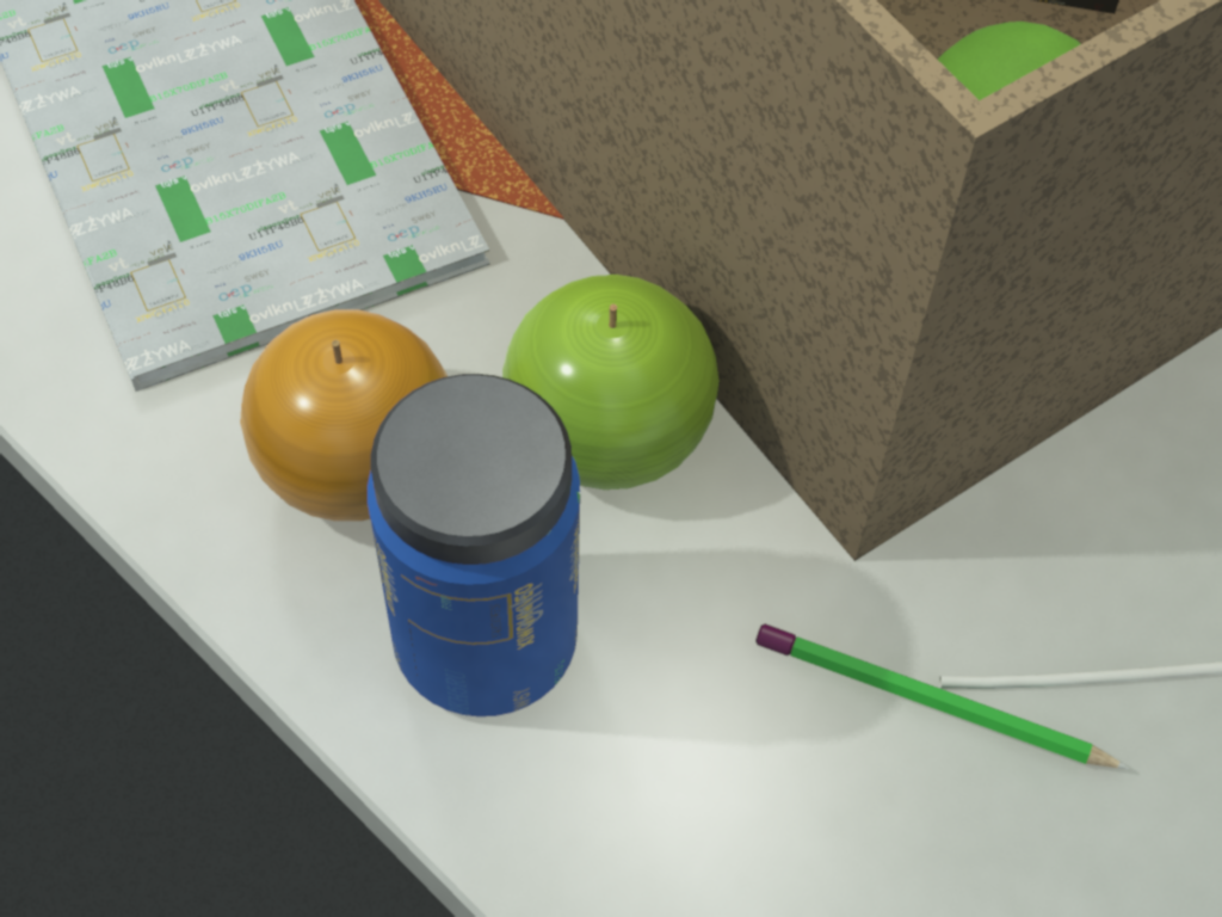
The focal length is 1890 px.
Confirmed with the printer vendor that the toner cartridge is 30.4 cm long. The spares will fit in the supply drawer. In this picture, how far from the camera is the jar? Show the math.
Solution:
Real span: about 5.9 cm
Edge pixels: (375, 545), (579, 545)
Span in pixels = 579 - 375 = 204 px
Distance = focal length * real span / span in pixels = 1890 * 5.9 / 204 = 54.7 cm
